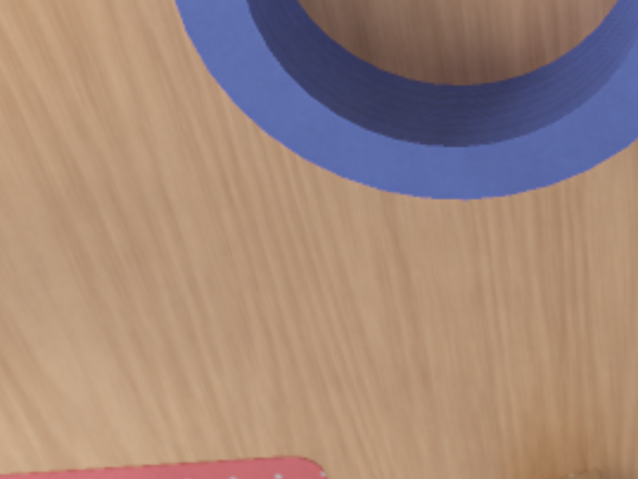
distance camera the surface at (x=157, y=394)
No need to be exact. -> 31 cm
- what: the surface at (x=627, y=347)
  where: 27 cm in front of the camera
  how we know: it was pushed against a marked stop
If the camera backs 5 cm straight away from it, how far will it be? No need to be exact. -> 32 cm
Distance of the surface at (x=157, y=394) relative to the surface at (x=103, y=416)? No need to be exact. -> 2 cm
